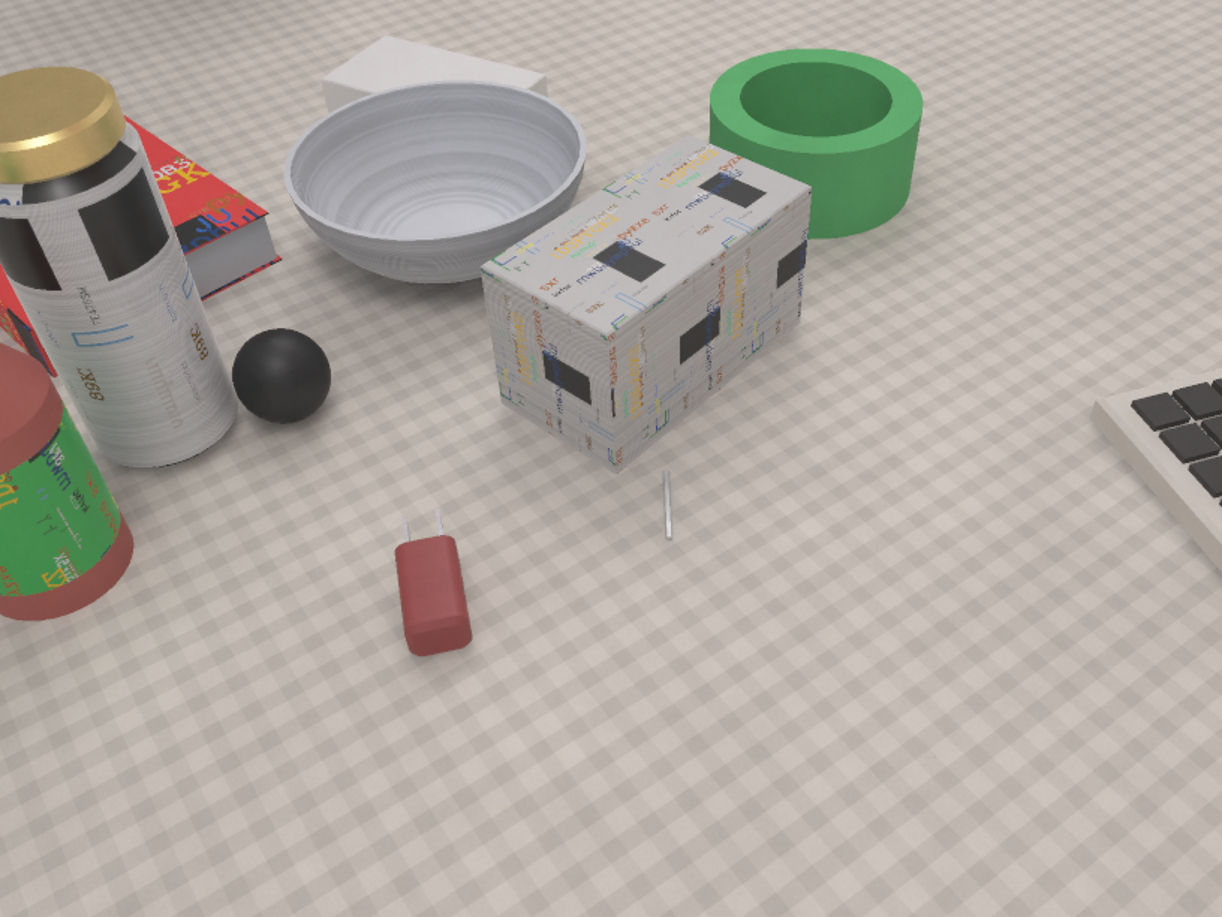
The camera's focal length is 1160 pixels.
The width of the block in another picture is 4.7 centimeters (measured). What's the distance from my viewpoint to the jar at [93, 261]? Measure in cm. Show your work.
True size ≈ 5.9 cm
Opposite edges: (21, 304), (171, 226)
Apparent size = sqrt((171 - 21)^2 + (304 - 226)^2) = 169 px
Depth = focal length * true size / apparent size = 1160 * 5.9 / 169 = 40.5 cm
